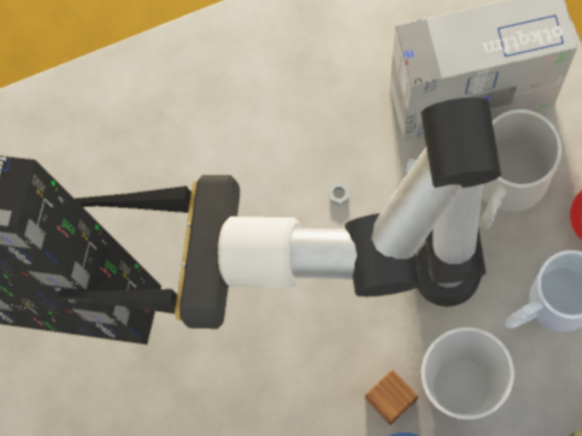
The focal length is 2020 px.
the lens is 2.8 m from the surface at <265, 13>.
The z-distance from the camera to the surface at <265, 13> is 2.8 m.
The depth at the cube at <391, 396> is 2.63 m.
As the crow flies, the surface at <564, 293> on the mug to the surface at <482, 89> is 0.31 m.
